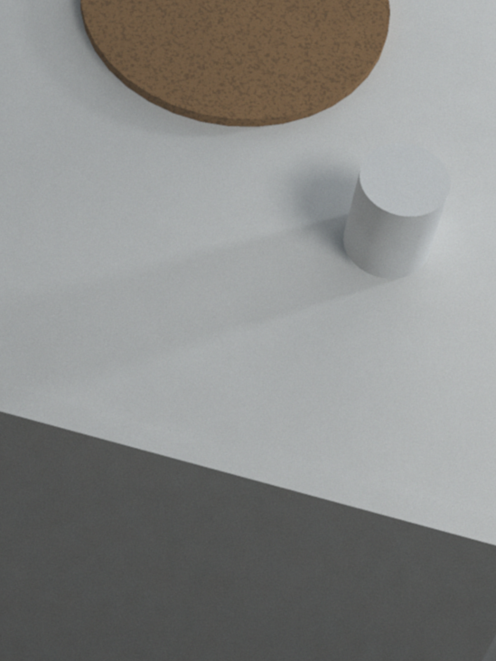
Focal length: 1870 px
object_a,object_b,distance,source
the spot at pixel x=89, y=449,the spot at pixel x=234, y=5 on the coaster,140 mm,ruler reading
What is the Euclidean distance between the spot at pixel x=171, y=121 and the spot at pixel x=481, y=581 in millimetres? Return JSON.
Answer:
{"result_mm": 145}
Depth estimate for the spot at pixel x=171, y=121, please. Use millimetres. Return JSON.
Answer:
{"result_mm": 496}
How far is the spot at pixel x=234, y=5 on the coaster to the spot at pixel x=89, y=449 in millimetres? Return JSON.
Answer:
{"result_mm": 140}
